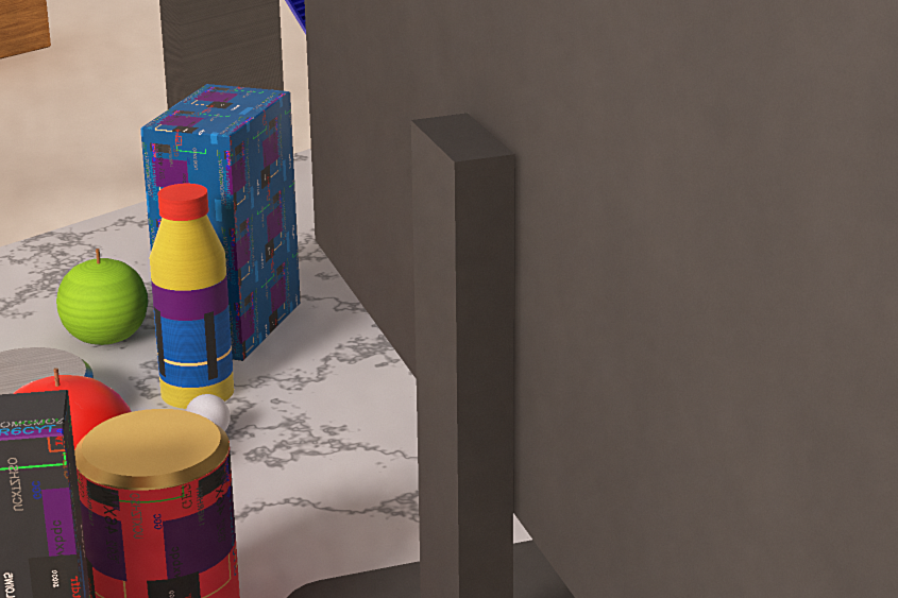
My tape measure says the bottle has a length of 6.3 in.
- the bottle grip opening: 2.1 in
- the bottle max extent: 6.3 in
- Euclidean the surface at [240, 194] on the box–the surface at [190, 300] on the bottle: 4.2 in
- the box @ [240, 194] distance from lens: 53.3 in
